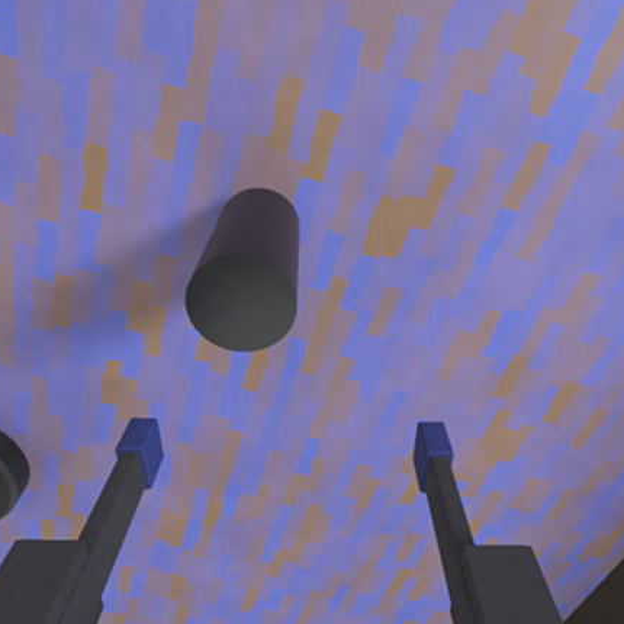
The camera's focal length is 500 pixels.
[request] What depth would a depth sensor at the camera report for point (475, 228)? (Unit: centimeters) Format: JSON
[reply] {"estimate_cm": 26.4}
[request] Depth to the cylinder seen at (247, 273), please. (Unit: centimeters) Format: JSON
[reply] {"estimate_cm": 18.1}
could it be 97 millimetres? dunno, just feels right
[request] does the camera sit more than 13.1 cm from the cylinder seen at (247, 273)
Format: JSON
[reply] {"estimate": true}
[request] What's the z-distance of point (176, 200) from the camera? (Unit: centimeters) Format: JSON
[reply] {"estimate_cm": 25.6}
